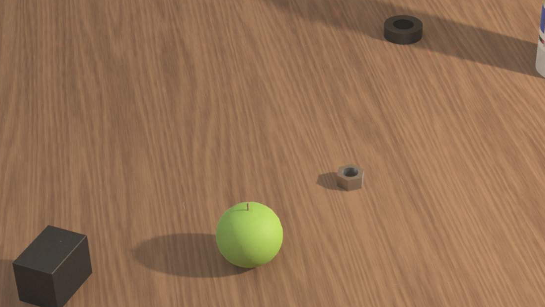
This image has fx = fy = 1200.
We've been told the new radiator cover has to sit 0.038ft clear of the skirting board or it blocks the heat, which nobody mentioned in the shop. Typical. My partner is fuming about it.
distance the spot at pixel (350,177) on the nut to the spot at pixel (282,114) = 0.6ft
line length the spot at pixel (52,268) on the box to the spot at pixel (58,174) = 0.9ft
